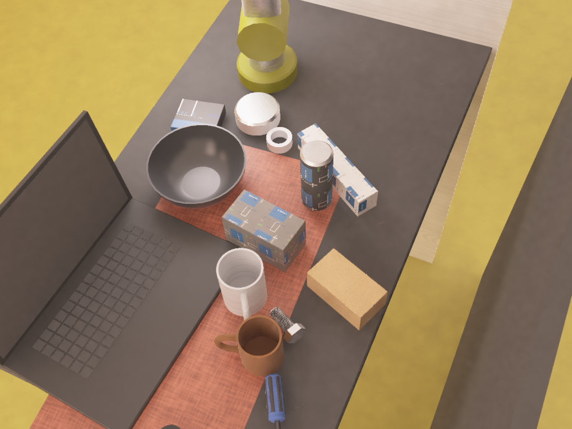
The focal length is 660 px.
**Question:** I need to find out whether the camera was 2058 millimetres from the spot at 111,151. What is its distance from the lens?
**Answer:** 2380 millimetres.

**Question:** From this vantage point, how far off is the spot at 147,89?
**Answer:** 2543 millimetres.

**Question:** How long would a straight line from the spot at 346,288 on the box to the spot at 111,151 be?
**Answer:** 1582 millimetres.

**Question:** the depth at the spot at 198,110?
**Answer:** 1257 millimetres.

